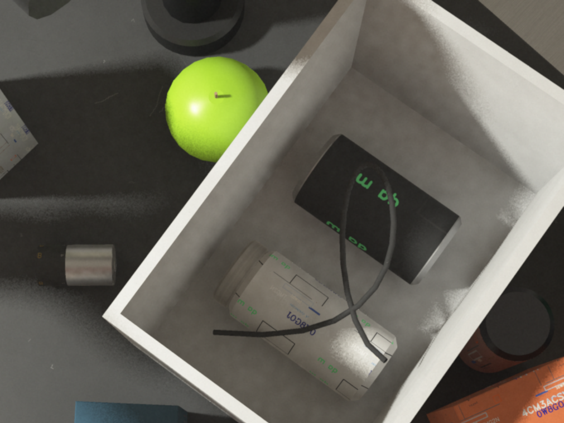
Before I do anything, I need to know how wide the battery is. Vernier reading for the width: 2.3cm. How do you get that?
Real size = 2.3 cm (as stated)
There's nothing to calculate: the width is 2.3 cm.
